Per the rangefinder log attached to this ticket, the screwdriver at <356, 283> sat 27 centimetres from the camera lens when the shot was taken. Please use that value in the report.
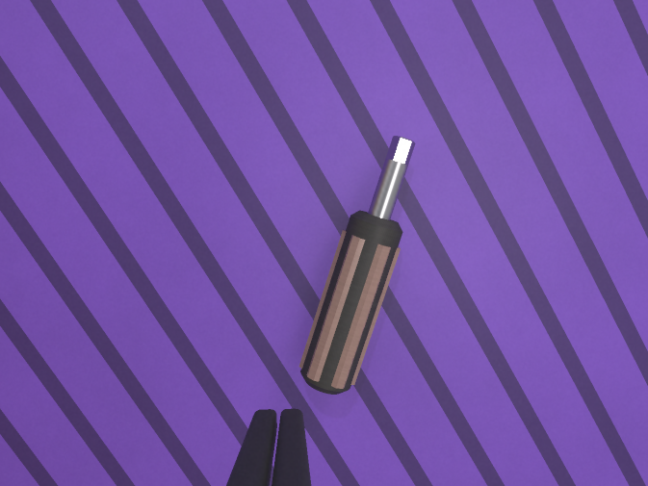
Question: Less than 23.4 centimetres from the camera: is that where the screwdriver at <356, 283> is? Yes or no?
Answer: no

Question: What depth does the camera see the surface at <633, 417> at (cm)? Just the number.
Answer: 32

